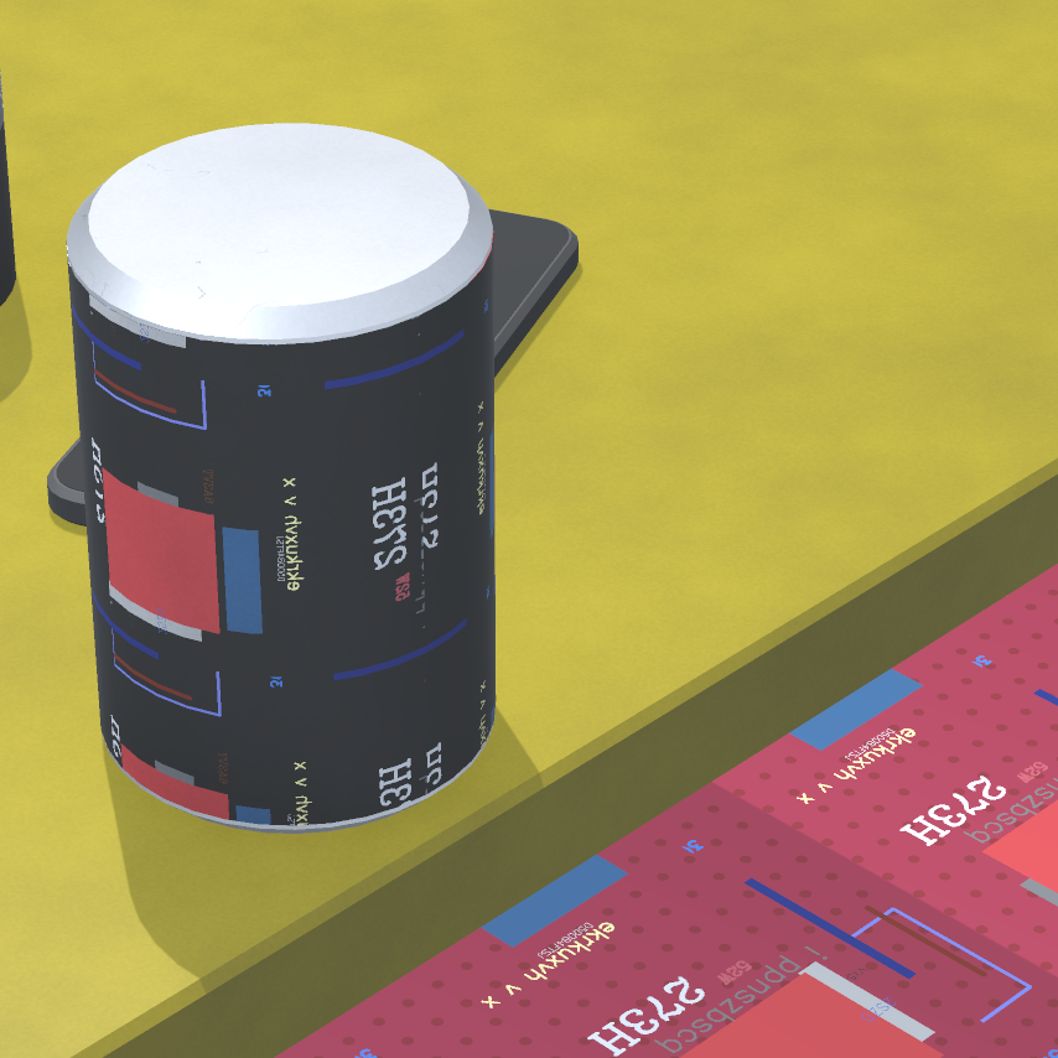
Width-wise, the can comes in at 72 mm.
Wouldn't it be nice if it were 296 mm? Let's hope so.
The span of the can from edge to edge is 72 mm.
